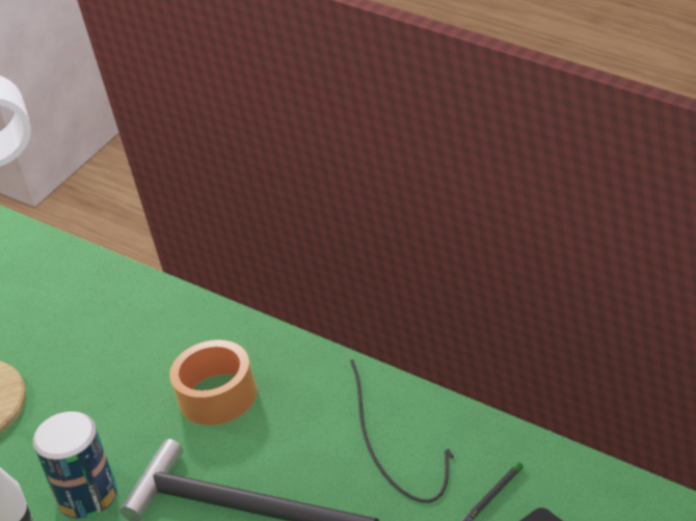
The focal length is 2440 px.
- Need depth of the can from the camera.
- 2.78 metres
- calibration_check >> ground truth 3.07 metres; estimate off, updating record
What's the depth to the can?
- 3.07 metres
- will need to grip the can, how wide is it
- 0.08 metres
